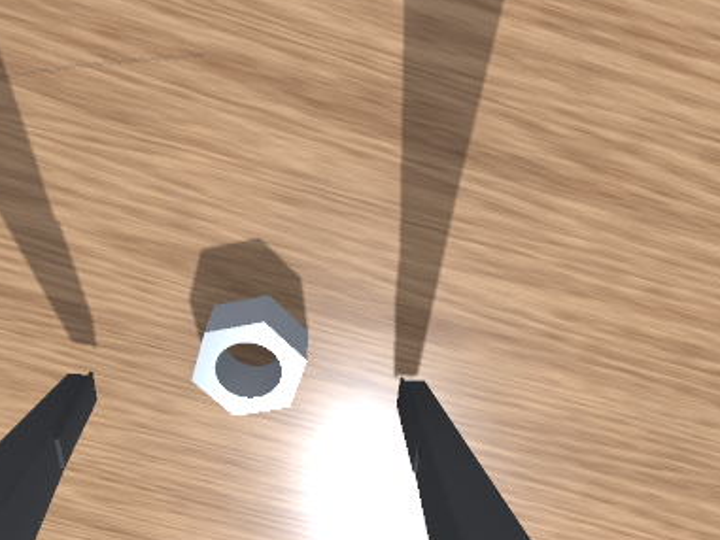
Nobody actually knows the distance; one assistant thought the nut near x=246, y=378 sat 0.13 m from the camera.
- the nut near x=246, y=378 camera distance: 0.148 m
